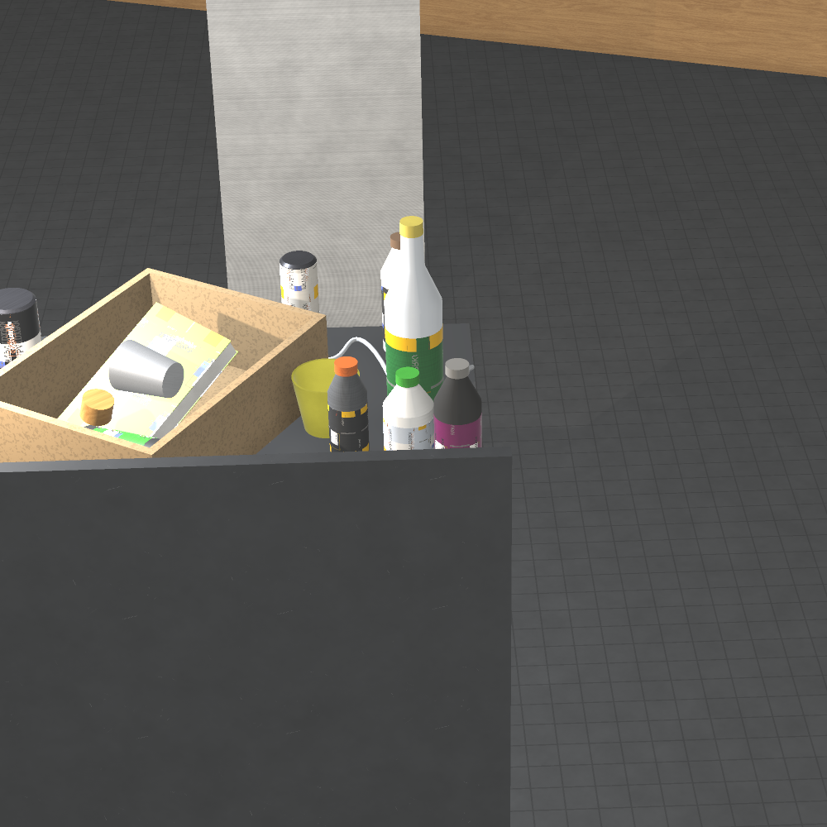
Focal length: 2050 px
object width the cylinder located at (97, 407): 0.04 metres
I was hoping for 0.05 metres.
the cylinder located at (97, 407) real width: 0.04 metres
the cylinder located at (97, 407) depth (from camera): 2.63 metres
